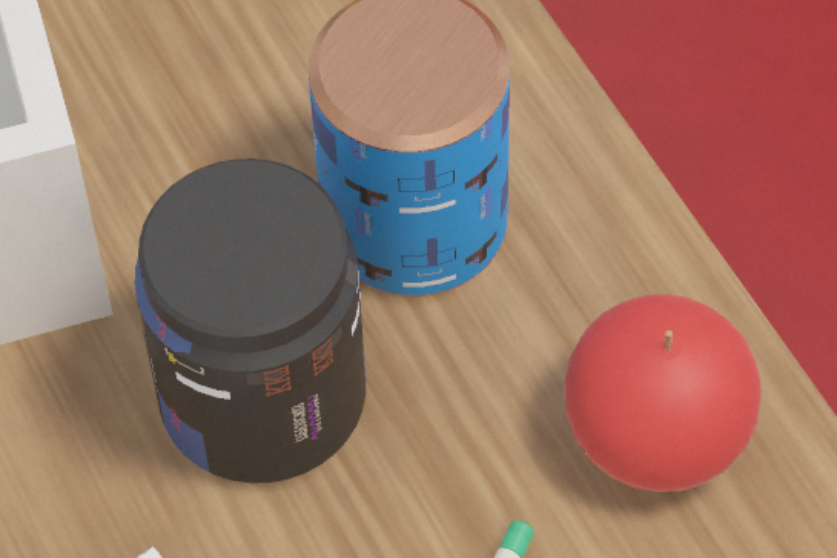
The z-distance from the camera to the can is 95.4 cm.
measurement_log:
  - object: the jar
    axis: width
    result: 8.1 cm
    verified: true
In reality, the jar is 8.1 cm wide.
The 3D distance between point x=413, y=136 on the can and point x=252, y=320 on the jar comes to 9.9 cm.
